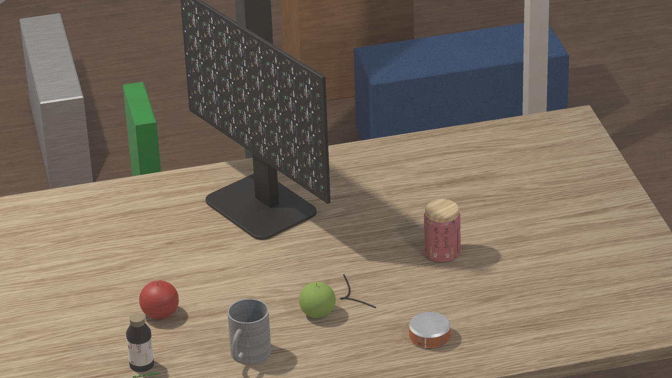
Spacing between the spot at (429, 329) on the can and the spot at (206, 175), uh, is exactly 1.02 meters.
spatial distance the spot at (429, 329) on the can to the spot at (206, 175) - 1.02 meters.
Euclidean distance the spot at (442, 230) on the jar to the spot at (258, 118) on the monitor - 0.59 meters.
